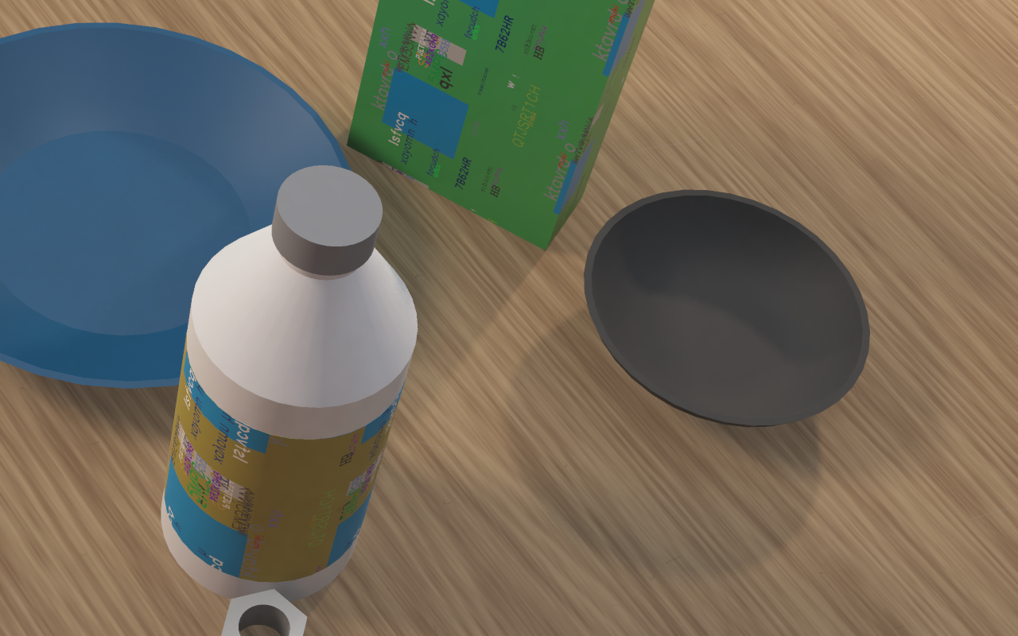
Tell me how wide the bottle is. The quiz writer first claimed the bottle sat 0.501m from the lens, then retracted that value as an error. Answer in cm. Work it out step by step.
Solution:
Distance from the camera ~ 60.7 cm
Edge pixels: (181, 366), (398, 400)
Apparent span = sqrt((398 - 181)**2 + (400 - 366)**2) = 220 px
Focal length ~ 2000 px
Physical span = distance from the camera * apparent span / focal length = 60.7 * 220 / 2000 = 6.7 cm
